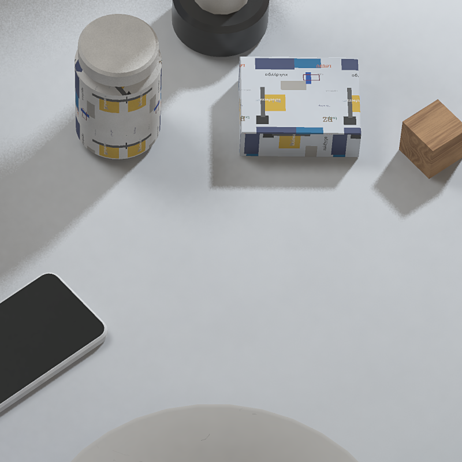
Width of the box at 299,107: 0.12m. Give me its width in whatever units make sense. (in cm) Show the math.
Physical size ~ 12.0 cm (from the question)
So the width is 12.0 cm.
